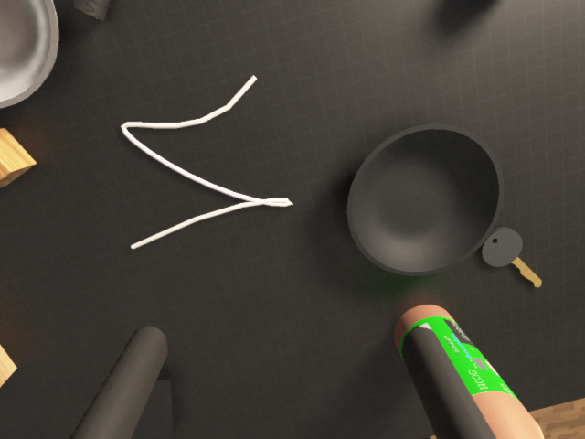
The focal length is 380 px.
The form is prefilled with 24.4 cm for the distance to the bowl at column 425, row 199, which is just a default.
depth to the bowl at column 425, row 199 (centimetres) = 24.2
